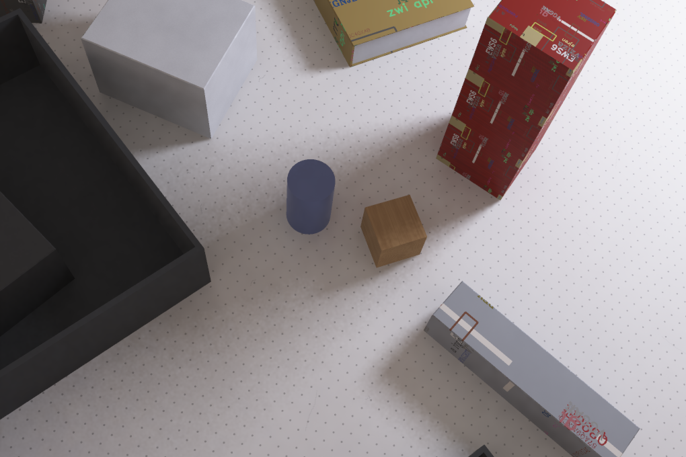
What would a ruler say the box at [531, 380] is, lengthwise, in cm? around 18.3 centimeters
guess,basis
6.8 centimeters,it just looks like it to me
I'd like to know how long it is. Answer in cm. I'd say 18.3 centimeters.
